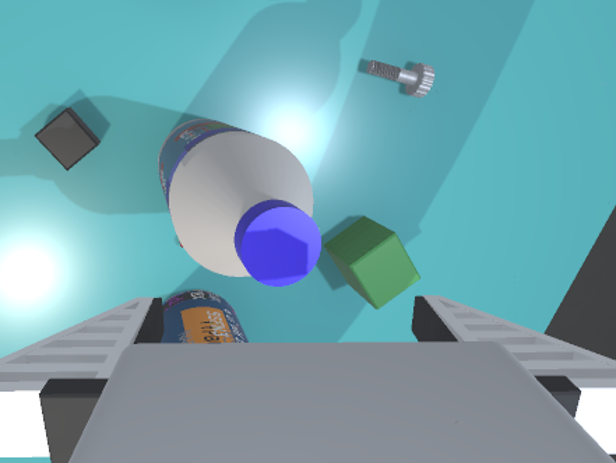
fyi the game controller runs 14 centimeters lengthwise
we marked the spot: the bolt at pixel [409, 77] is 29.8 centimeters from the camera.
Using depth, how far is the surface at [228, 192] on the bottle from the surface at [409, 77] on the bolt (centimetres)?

18.2

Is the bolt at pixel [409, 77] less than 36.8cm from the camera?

yes

